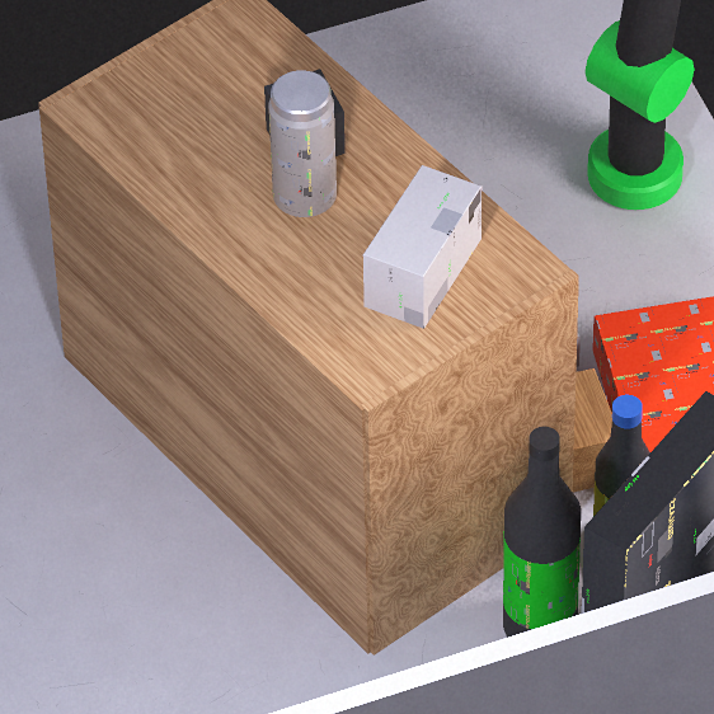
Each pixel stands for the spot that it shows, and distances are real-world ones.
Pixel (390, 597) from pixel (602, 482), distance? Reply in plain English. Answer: 24 cm or so.
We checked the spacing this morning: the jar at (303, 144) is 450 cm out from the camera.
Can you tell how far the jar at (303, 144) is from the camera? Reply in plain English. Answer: No need to estimate: it's 450 cm.
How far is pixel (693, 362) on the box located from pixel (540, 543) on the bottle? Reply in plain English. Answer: It comes to 40 cm.
